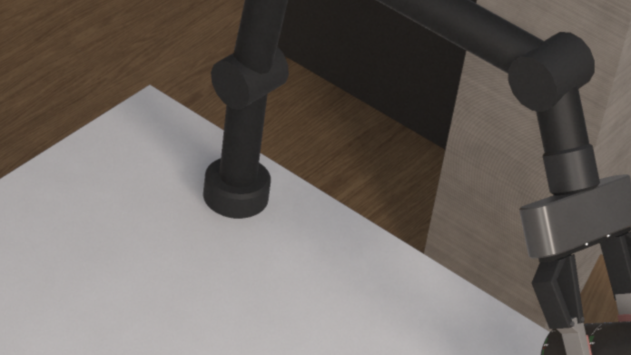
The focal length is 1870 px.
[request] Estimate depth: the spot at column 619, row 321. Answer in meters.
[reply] 1.71
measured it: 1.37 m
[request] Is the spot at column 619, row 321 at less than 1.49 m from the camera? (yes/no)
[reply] yes
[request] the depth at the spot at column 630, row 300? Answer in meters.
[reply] 1.39
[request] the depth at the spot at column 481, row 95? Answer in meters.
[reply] 2.38
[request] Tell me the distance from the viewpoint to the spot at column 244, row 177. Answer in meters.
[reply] 1.57
